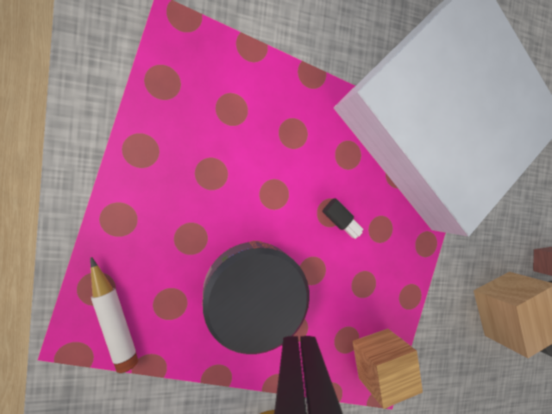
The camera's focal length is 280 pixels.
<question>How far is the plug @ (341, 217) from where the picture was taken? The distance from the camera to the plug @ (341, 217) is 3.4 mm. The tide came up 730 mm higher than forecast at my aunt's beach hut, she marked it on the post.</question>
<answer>It looks closer to 255 mm, so I'd double-check that 3.4 mm.</answer>
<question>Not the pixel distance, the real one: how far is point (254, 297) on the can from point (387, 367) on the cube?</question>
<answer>134 mm</answer>
